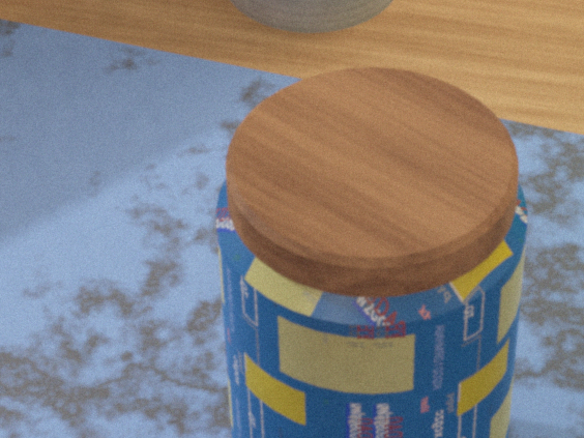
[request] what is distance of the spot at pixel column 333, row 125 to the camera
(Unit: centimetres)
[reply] 53.3
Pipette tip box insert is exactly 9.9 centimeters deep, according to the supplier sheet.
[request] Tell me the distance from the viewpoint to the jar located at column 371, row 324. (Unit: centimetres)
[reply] 50.7
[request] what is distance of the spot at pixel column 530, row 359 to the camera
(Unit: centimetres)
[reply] 66.7
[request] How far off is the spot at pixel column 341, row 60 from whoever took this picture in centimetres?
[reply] 78.4
